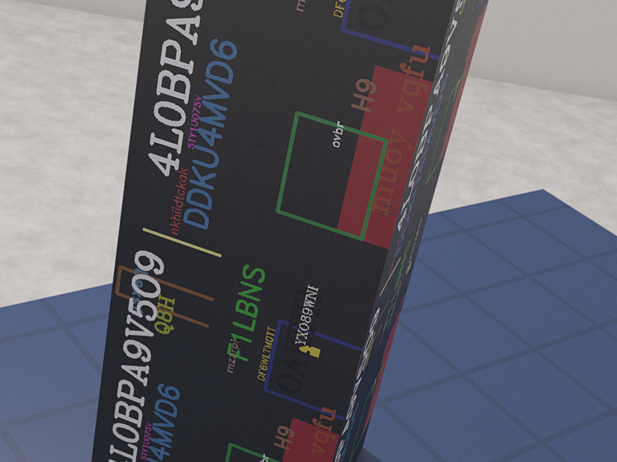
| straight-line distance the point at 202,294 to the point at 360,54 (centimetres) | 7.8 |
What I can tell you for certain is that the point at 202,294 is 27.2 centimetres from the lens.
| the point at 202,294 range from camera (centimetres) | 27.2 |
